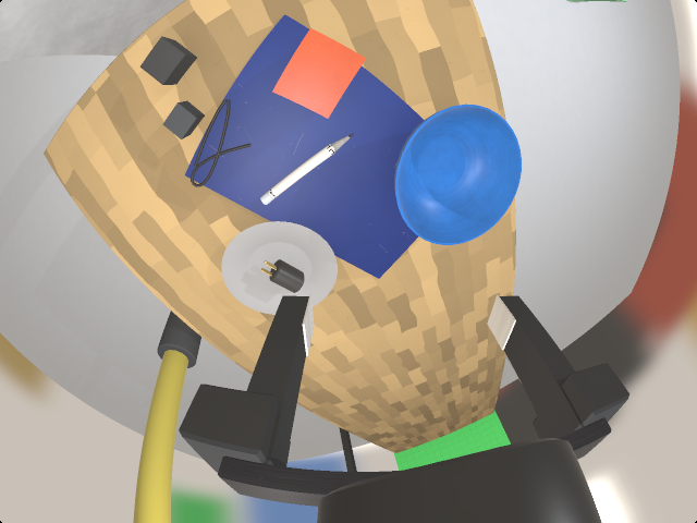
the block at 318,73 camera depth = 18.7 centimetres.
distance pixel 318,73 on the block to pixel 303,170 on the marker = 13.4 centimetres.
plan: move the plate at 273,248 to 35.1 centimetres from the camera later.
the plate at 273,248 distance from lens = 37.6 centimetres.
